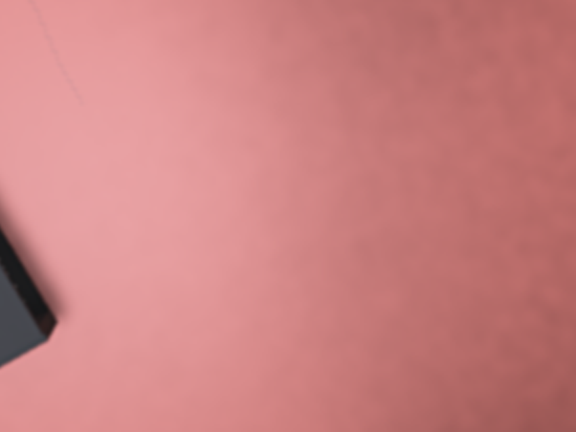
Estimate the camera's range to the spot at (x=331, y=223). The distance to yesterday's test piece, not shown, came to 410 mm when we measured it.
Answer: ~139 mm.
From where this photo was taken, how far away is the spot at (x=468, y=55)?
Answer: ~137 mm.
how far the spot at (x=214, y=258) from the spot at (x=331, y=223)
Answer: ~14 mm.
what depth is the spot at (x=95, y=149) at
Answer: ~136 mm.
